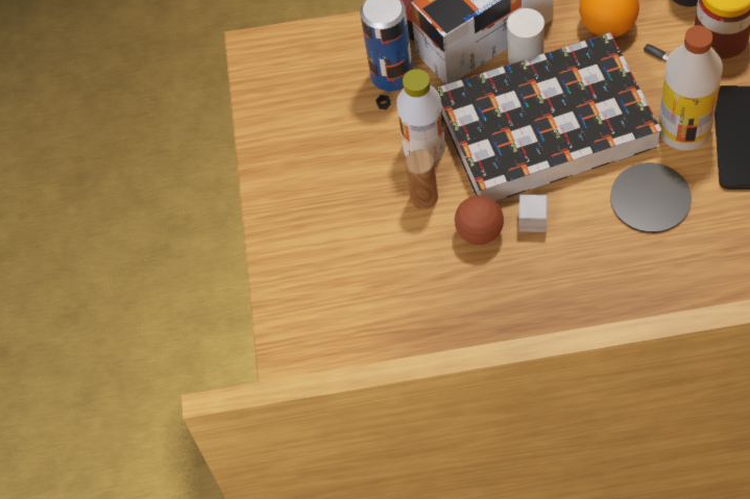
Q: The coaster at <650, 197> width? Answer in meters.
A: 0.09 metres
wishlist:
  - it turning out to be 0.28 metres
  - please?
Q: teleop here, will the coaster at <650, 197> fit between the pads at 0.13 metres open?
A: yes
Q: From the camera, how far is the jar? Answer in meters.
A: 1.72 metres
